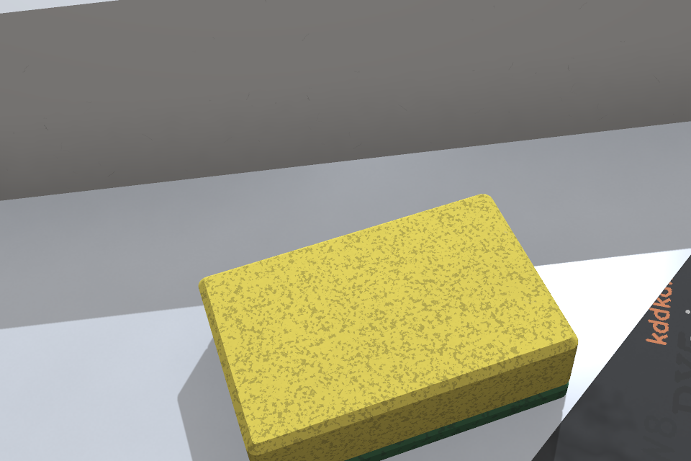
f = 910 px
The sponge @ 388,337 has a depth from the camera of 23.6 cm.
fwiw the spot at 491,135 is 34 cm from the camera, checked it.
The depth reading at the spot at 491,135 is 34 cm.
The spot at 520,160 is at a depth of 33.7 cm.
